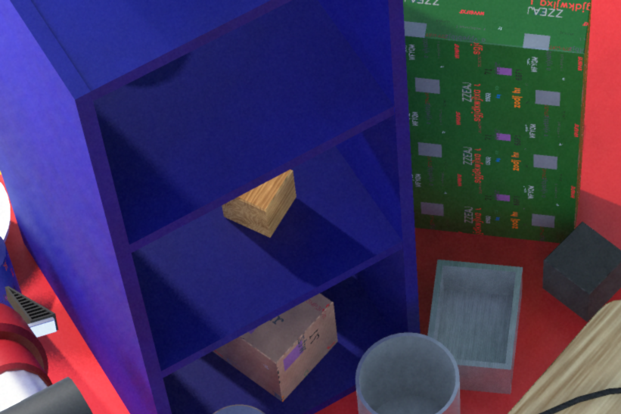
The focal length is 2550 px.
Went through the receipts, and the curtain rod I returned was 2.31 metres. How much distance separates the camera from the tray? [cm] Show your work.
Actual size ≈ 7.4 cm
Edges: (430, 321), (517, 331)
Size in pixels = √((517 − 430)² + (331 − 321)²) = 88 px
Distance from the camera = focal length × actual size / size in pixels = 2550 × 7.4 / 88 = 214.4 cm
